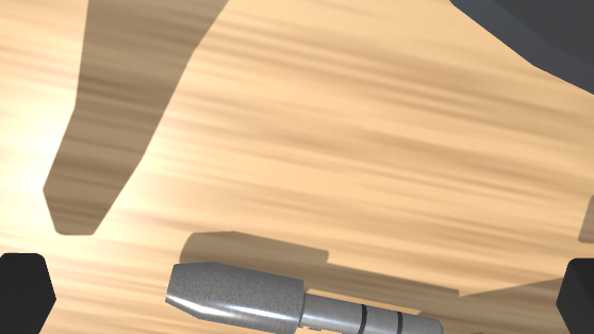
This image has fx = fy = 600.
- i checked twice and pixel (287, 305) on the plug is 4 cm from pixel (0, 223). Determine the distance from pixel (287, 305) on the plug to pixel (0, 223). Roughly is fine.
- 4 cm
